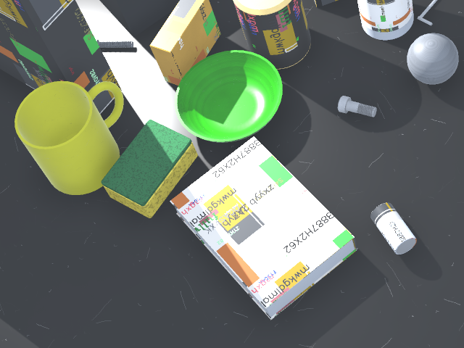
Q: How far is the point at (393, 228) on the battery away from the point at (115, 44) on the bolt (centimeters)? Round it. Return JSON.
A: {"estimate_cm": 44}
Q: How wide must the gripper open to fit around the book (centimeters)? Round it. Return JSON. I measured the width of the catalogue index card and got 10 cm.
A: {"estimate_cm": 12}
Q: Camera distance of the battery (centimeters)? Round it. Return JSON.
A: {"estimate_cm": 114}
